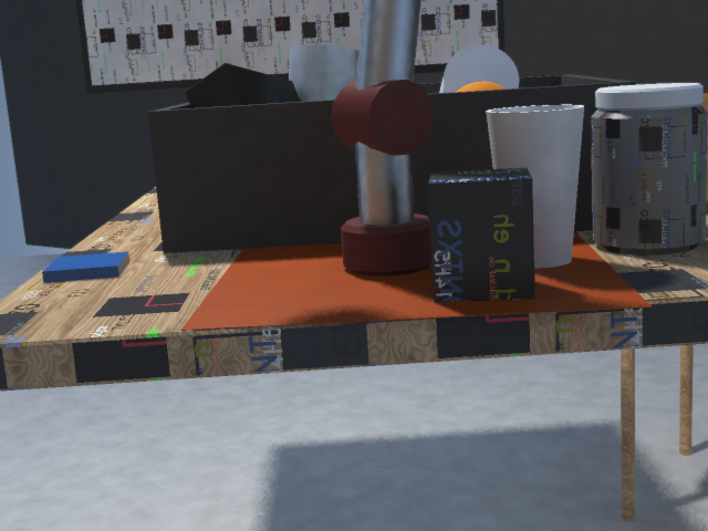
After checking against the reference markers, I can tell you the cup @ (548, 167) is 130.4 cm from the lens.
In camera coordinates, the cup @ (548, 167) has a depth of 130.4 cm.
